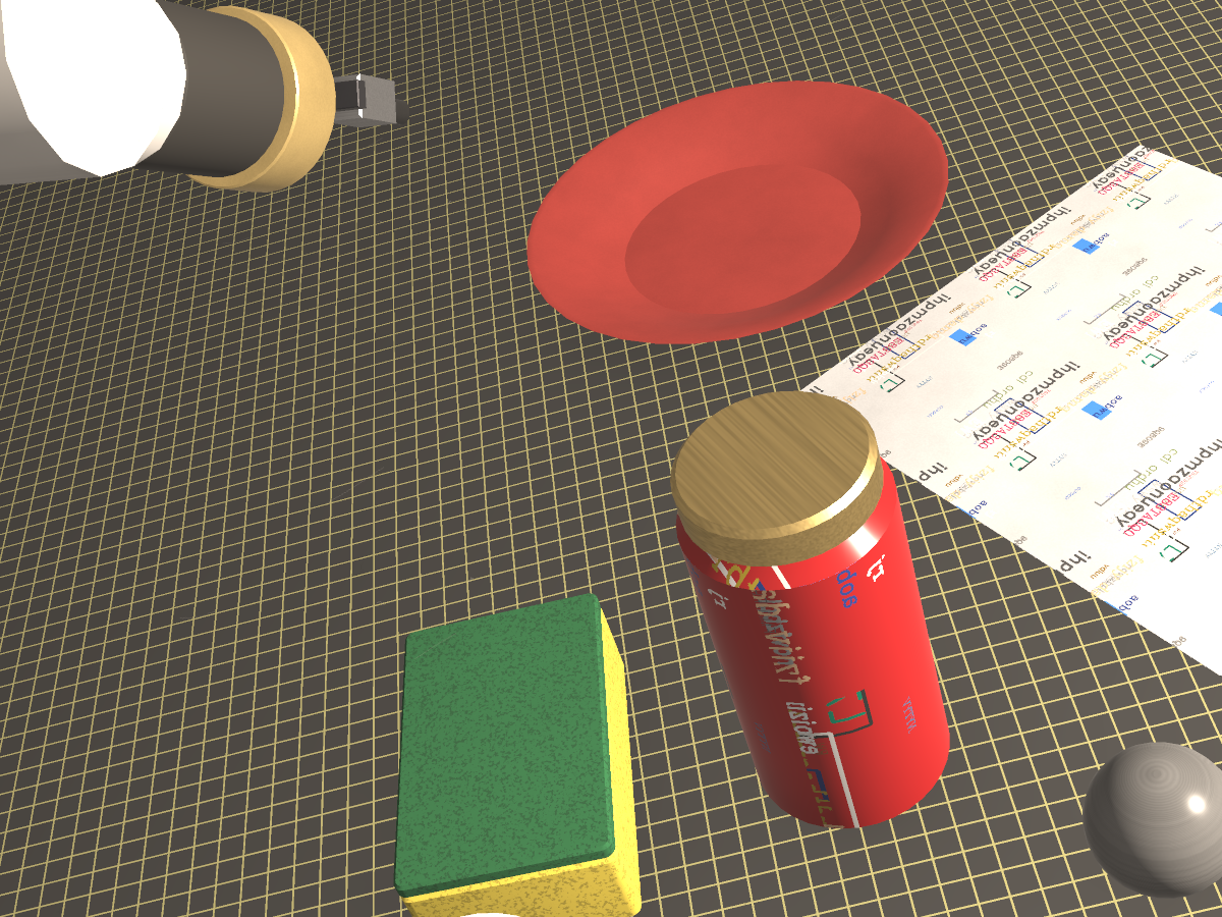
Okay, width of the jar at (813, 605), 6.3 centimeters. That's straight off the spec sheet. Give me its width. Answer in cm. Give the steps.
Real size ≈ 6.3 cm (your figure)
There's nothing to calculate: the width is 6.3 cm.
